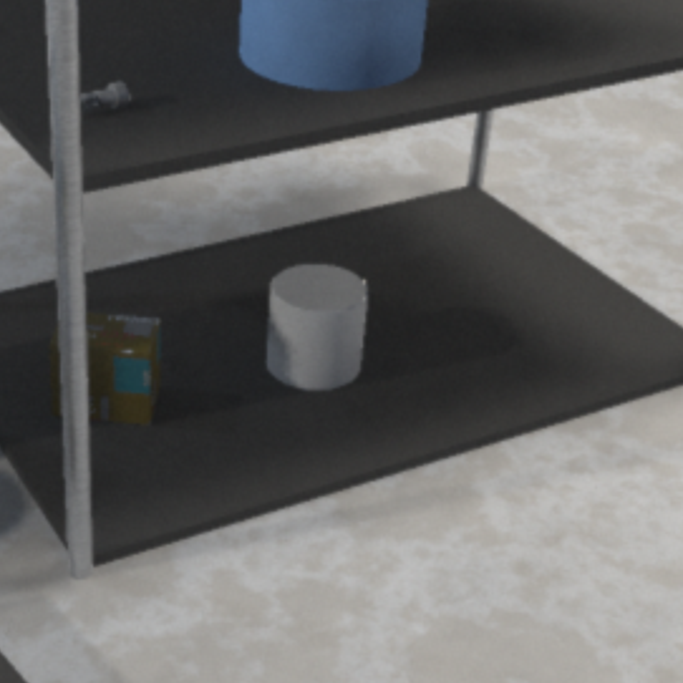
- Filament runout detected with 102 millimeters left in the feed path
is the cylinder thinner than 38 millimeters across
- no
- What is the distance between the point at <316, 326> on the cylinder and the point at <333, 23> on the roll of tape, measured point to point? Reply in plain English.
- A string stretched from the point at <316, 326> on the cylinder to the point at <333, 23> on the roll of tape would measure 224 millimeters.
